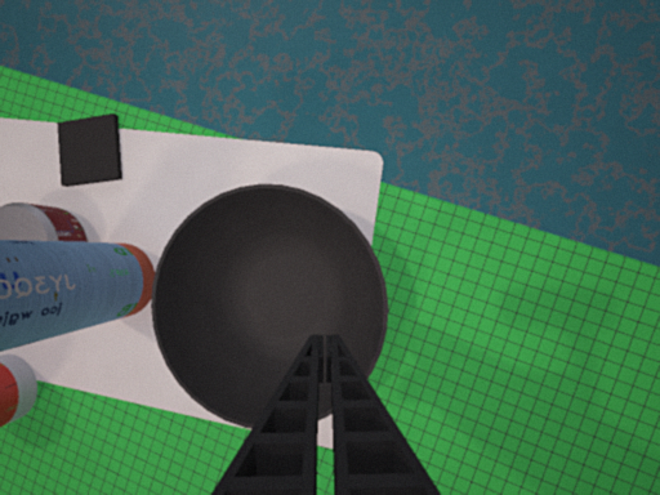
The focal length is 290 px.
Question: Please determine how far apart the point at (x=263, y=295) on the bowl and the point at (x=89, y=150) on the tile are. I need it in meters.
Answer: ~0.216 m

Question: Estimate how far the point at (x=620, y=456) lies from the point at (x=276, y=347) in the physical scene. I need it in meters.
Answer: Straight line: 0.273 m.

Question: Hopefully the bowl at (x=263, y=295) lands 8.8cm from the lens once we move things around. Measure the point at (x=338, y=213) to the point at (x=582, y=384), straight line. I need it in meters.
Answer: That's roughly 0.227 m.

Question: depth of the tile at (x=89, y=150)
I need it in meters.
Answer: Around 0.27 m.

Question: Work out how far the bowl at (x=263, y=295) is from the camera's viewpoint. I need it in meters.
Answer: It's 0.247 m away.

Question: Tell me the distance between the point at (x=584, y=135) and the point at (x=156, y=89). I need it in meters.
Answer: Estimated: 1.609 m.

